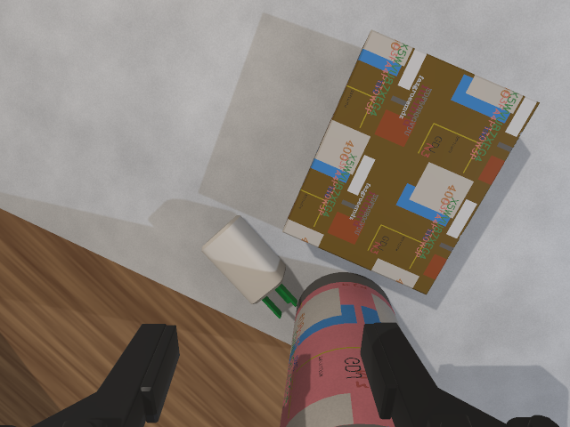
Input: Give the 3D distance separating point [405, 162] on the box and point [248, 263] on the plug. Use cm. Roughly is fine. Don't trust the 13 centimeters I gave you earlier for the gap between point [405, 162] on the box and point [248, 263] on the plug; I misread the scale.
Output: 10
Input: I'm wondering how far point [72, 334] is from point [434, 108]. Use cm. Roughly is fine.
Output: 28
